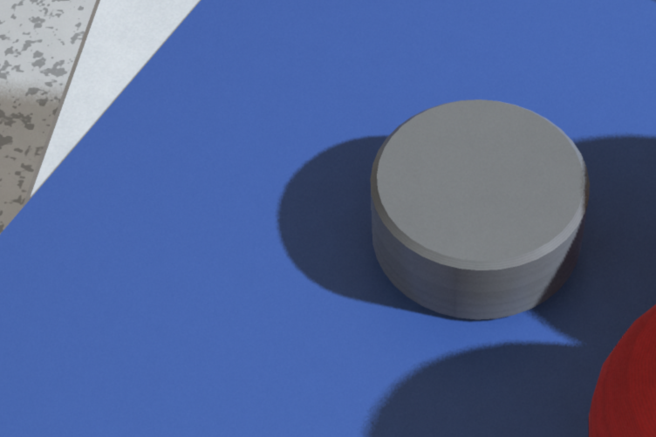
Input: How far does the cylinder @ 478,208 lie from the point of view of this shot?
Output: 323 millimeters.
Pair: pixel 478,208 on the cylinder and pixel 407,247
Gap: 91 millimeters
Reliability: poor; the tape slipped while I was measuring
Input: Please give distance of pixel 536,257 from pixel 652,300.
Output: 35 millimeters.
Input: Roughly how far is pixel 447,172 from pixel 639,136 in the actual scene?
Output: 61 millimeters.
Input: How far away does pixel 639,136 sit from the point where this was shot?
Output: 363 millimeters.
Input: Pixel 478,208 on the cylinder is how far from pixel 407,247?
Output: 18 millimeters.
